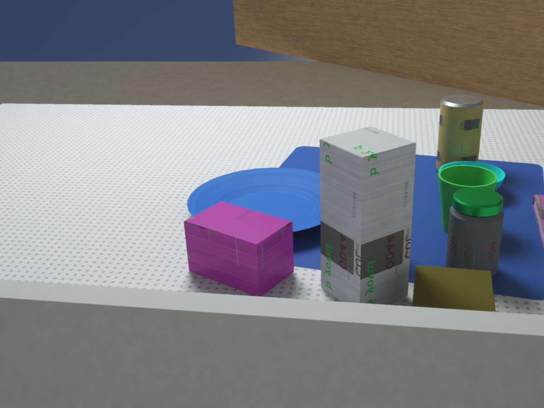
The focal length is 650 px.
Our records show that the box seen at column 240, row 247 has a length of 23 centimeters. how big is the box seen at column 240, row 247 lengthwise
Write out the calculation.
True span = 23.0 cm, as given
No estimate is needed, so the answer is 23.0 cm.
